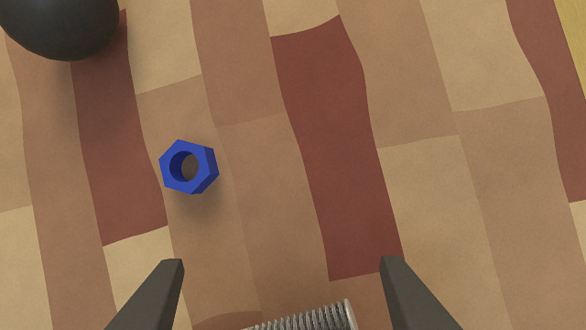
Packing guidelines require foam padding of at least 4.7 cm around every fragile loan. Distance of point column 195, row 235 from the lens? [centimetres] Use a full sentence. The distance between the lens and point column 195, row 235 is 19.2 cm.
